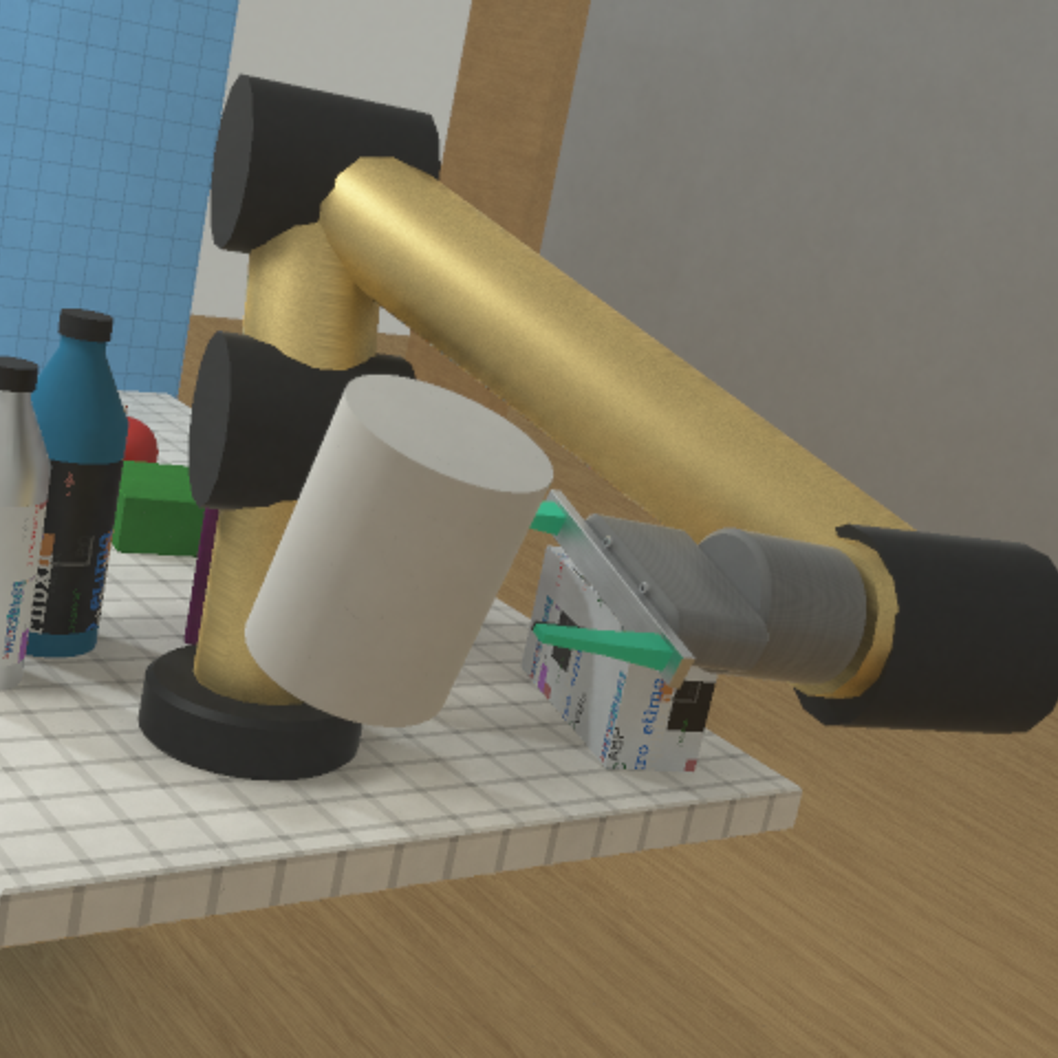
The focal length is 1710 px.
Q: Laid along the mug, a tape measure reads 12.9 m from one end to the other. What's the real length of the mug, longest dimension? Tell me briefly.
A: It looks closer to 12.9 cm, so I'd double-check that 12.9 m.
